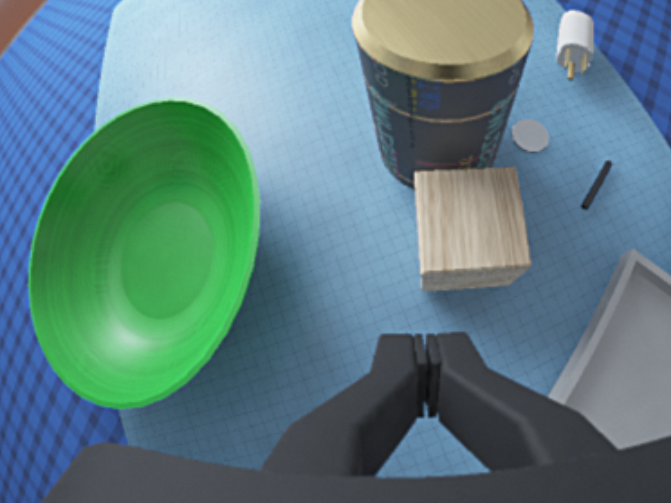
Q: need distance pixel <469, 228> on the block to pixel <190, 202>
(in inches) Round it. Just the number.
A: 7
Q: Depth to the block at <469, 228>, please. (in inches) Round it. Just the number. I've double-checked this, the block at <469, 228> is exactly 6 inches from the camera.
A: 6
